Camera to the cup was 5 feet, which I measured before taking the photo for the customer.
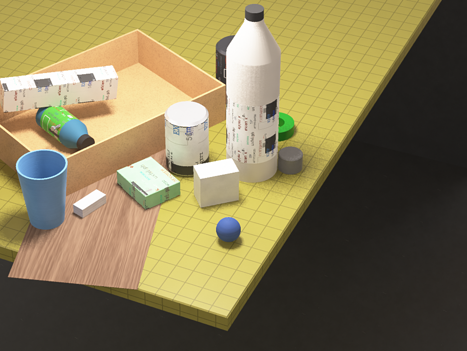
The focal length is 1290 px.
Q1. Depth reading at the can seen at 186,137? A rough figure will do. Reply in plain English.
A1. The camera is 5 feet from the can seen at 186,137.

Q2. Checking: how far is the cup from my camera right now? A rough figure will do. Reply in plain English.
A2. You said it's 5 feet.

